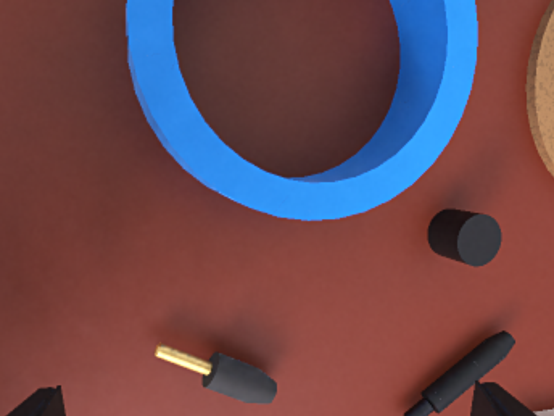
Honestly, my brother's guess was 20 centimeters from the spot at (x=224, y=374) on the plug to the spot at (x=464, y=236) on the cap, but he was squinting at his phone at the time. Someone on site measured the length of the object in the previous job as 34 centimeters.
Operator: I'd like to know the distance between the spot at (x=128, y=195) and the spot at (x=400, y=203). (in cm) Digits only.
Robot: 8.9
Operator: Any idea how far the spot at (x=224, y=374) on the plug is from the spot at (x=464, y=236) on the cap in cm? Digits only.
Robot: 8.7
